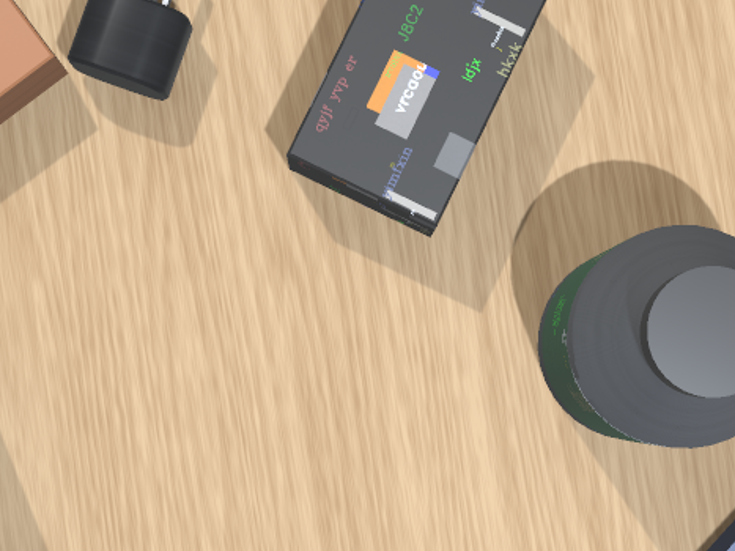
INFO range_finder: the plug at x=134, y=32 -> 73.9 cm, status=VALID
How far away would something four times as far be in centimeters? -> 295.6 cm
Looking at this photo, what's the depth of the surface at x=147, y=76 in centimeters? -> 74 cm
